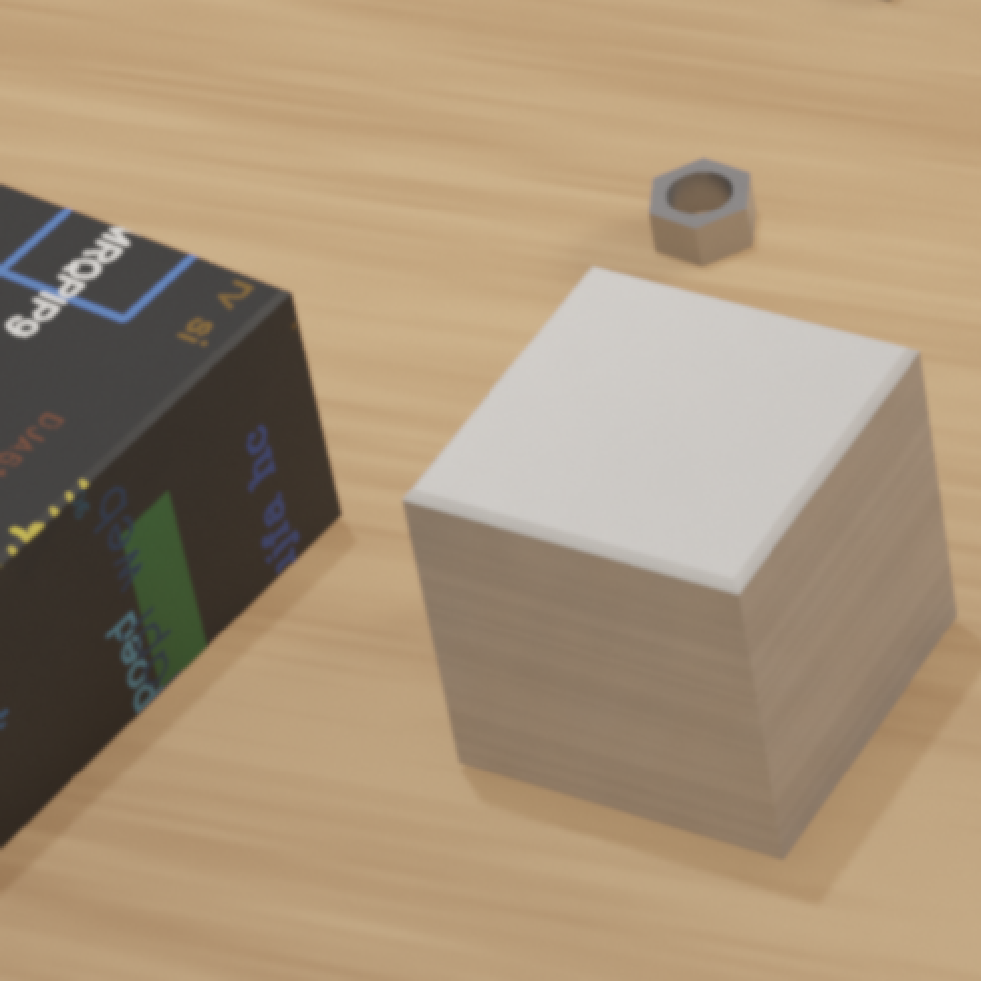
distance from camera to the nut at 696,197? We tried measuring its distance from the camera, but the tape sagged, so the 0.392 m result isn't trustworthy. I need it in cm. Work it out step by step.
Real size: about 1.4 cm
Edges: (650, 221), (754, 203)
Size in the image = sqrt((754 - 650)^2 + (221 - 203)^2) = 106 px
Focal length: about 6270 px
Depth = focal length * real size / size in the image = 6270 * 1.4 / 106 = 82.8 cm
